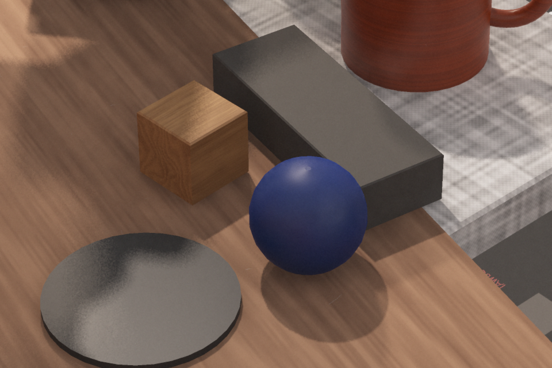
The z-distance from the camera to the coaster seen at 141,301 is 102.2 centimeters.
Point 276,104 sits 110.2 centimeters from the camera.
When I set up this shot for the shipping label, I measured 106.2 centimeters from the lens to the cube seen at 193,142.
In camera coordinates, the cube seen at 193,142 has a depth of 106.2 centimeters.
